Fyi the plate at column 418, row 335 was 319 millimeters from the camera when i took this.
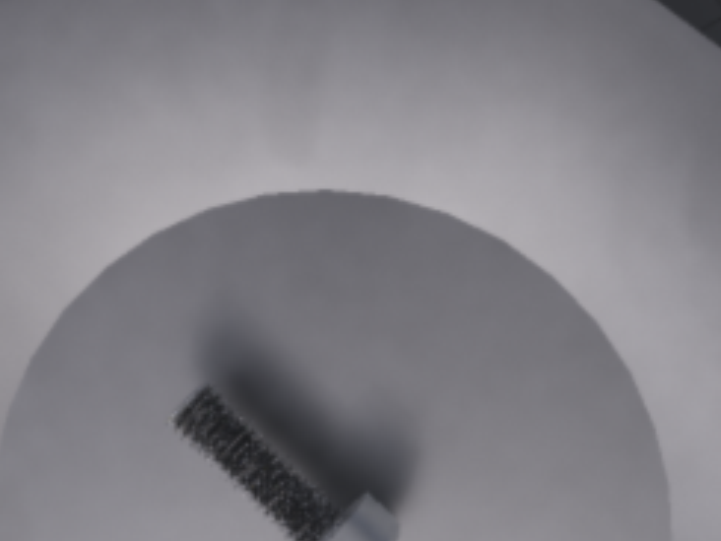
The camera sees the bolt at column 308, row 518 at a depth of 306 millimeters.
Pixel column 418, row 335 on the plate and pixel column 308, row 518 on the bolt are 56 millimeters apart.
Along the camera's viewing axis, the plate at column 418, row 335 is 319 millimeters out.
